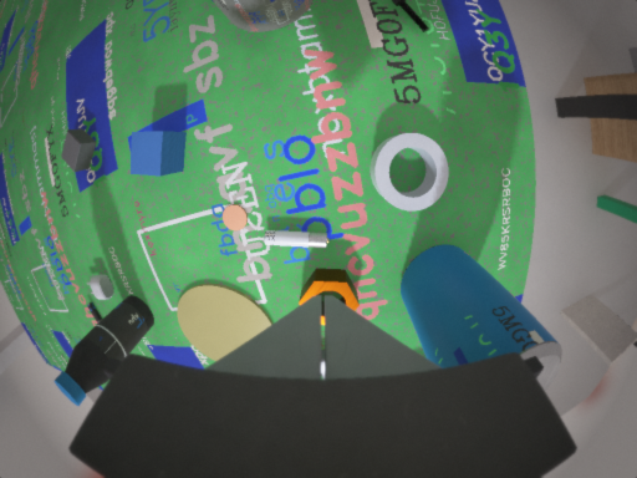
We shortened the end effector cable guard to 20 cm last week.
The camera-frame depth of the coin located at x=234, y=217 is 17 cm.
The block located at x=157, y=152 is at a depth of 13 cm.
